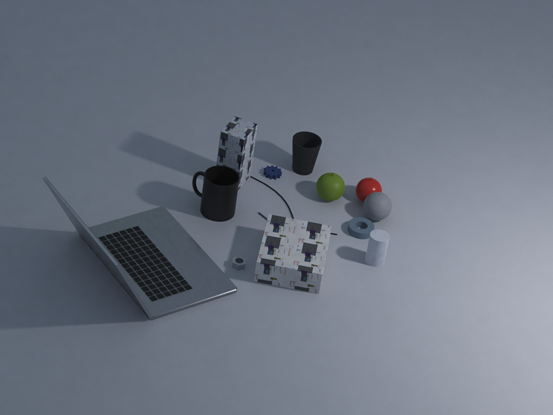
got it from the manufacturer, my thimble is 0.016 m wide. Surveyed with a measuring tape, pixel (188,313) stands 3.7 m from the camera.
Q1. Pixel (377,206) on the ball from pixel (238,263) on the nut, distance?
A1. It comes to 0.4 m.

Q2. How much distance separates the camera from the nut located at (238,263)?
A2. The depth is 3.84 m.

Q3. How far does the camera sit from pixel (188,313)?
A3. The answer is 3.7 m.

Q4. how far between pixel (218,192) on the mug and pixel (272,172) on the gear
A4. I get 0.26 m.

